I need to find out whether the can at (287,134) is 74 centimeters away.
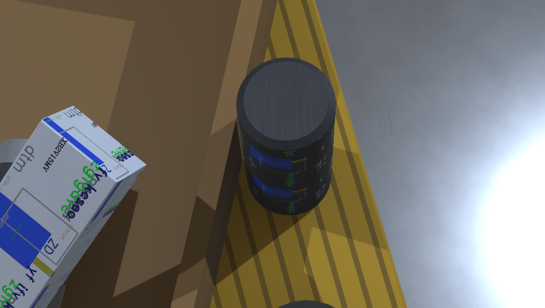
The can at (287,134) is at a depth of 65 centimeters.
